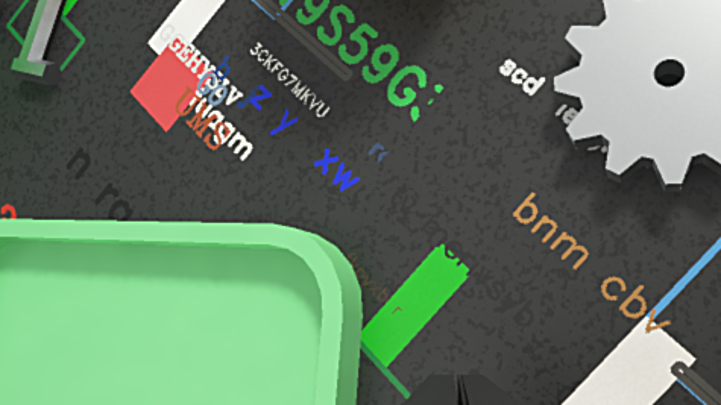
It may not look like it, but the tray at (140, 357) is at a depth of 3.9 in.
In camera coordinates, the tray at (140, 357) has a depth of 3.9 in.
